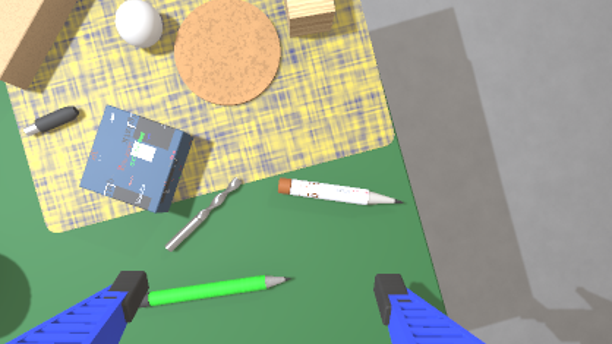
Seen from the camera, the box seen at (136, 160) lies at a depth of 13 in.
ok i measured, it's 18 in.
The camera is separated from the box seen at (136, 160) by 18 in.
